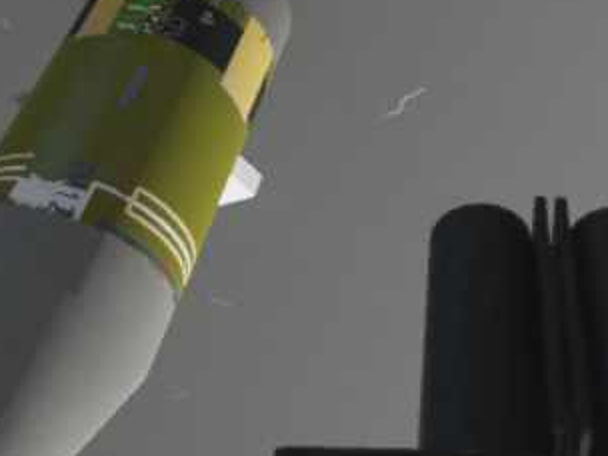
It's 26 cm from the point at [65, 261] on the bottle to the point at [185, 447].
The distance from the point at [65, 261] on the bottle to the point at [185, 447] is 26 cm.
